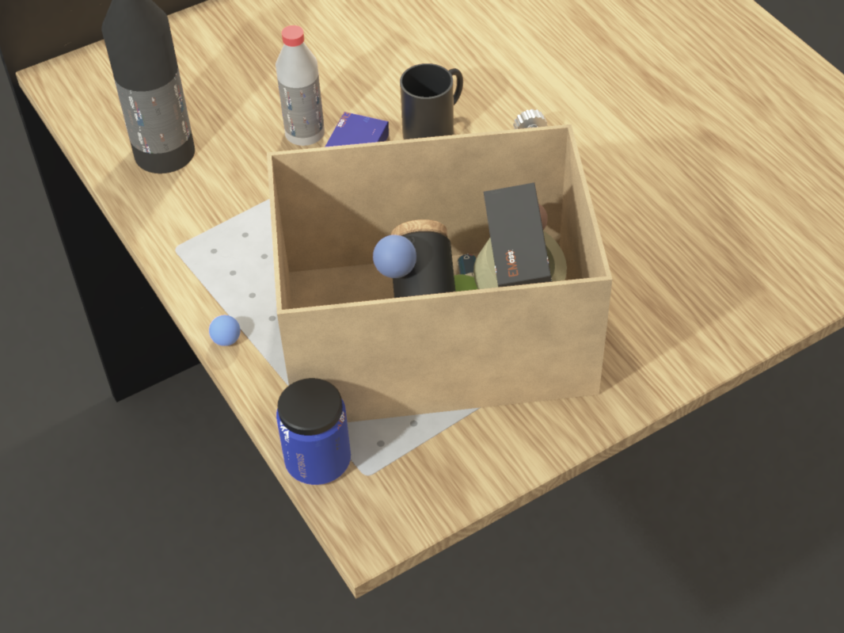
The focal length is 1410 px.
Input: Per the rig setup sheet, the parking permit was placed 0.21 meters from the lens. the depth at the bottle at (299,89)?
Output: 1.98 meters
